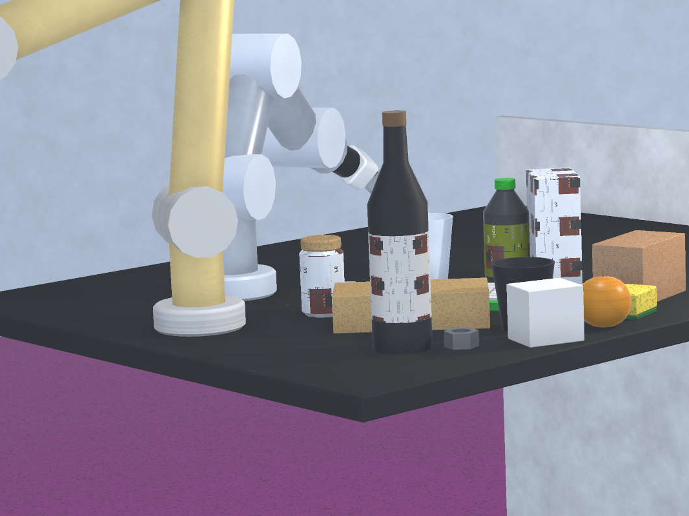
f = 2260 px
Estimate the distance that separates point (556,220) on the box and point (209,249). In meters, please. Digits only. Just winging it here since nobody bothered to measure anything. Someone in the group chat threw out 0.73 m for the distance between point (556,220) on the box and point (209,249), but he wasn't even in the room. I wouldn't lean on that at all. 0.52
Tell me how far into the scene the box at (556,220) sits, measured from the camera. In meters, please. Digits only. 3.19
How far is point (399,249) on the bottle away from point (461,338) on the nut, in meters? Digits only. 0.14
